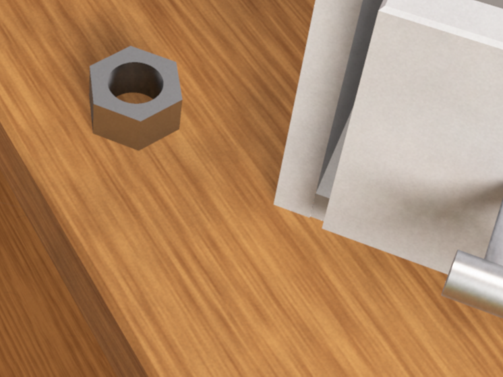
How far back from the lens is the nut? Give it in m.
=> About 0.38 metres.
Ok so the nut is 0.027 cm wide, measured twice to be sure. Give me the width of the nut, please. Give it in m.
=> 0.027 cm can't be right. It looks like about 0.027 metres.
